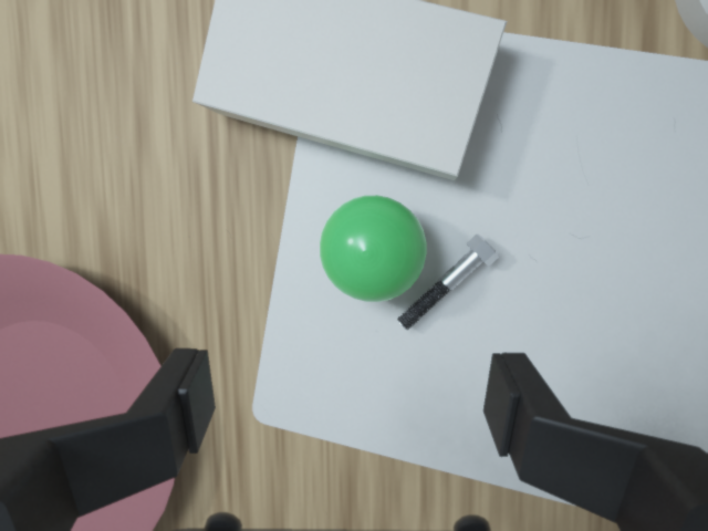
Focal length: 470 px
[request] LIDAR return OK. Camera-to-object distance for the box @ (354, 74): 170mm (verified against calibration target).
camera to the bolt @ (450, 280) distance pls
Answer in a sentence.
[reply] That's 188mm.
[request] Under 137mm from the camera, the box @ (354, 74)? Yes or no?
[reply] No.
